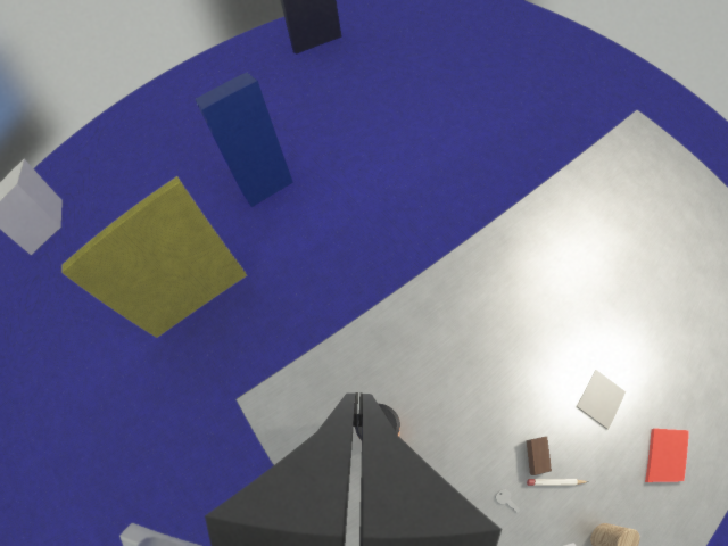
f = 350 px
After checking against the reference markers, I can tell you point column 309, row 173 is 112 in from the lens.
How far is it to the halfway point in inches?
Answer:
56 in
